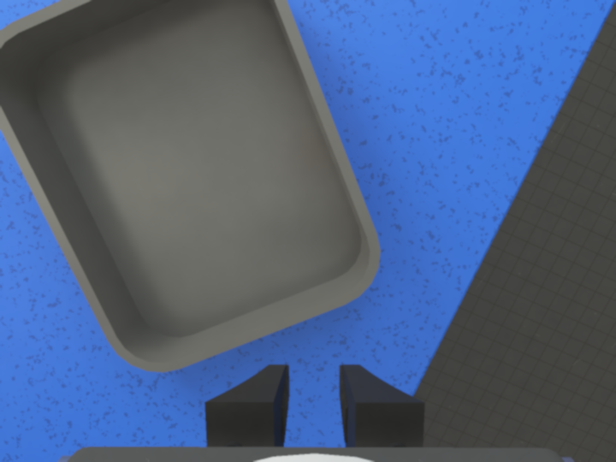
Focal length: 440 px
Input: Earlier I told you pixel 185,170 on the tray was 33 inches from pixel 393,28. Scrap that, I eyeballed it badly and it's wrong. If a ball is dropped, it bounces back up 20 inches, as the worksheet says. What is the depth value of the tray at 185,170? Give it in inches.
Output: Approximately 9.5 inches
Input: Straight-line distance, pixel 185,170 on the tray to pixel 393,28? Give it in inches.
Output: Approximately 5.4 inches
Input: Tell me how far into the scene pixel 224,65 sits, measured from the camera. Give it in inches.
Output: Approximately 9.2 inches
